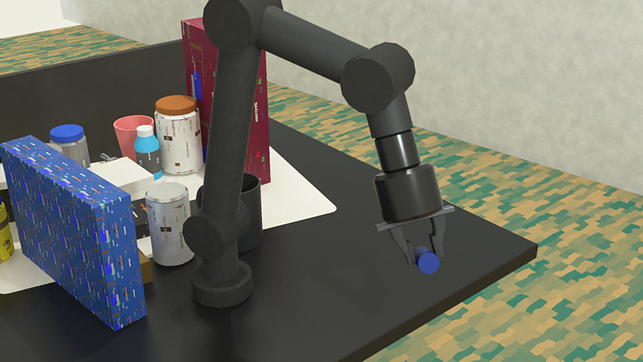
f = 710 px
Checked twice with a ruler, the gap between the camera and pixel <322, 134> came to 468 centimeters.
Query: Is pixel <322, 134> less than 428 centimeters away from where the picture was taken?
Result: no
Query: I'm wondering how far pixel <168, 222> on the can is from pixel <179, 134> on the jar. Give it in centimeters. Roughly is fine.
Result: 42 centimeters
